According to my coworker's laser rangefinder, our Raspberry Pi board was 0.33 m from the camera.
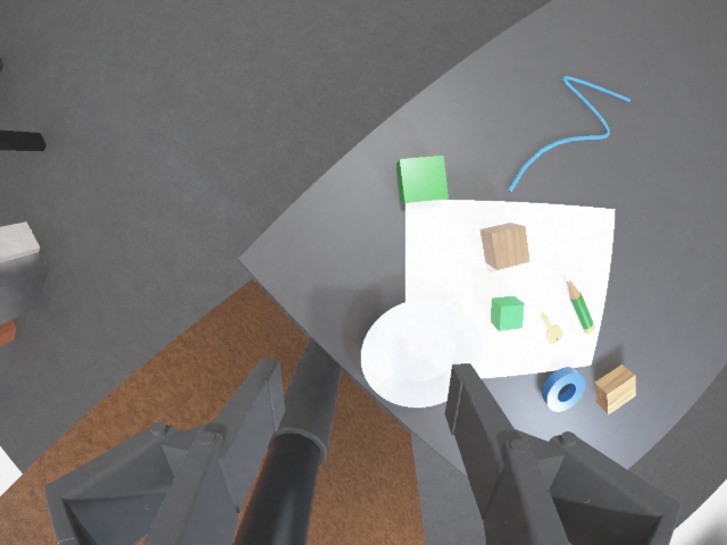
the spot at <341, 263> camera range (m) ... 0.371
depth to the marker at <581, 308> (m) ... 0.356
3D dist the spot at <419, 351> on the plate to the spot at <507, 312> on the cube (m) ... 0.114
